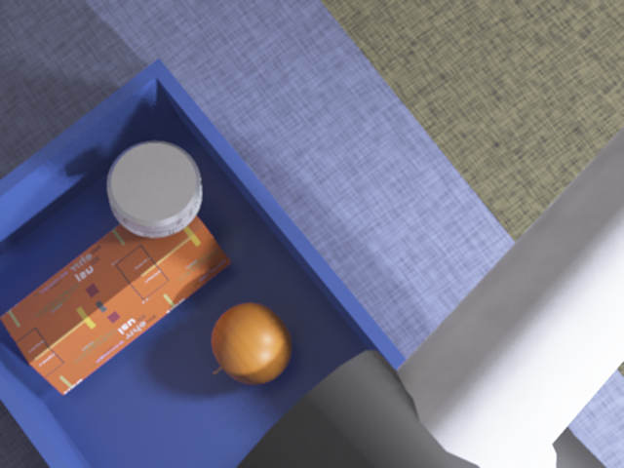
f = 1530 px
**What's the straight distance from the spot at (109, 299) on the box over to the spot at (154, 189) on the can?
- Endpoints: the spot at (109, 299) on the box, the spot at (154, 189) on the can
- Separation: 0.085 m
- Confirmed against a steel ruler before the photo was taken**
0.085 m.

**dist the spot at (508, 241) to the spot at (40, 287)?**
0.347 m.

